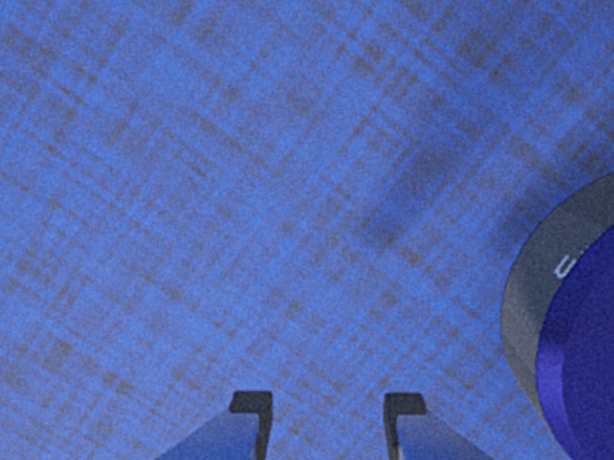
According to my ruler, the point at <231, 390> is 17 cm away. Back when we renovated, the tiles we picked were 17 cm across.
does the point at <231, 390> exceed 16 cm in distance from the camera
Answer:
Yes
